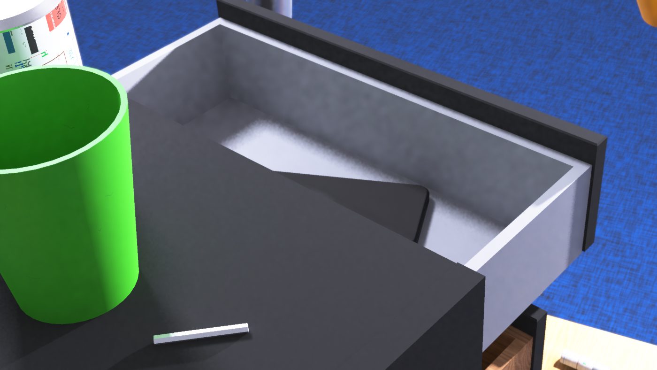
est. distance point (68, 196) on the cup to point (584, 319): 1852 mm.
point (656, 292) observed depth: 2173 mm.
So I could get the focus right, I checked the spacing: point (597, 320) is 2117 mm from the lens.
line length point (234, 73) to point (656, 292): 1625 mm.
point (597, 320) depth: 2117 mm.
